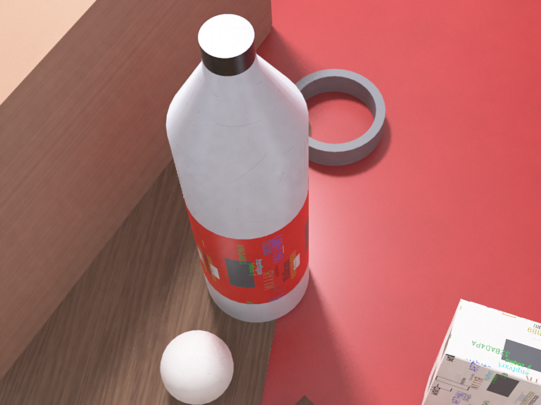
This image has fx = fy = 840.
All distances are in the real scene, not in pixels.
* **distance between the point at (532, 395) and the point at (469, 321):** 6 cm
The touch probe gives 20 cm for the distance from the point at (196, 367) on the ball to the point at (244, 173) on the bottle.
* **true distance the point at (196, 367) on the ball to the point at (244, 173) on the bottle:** 20 cm
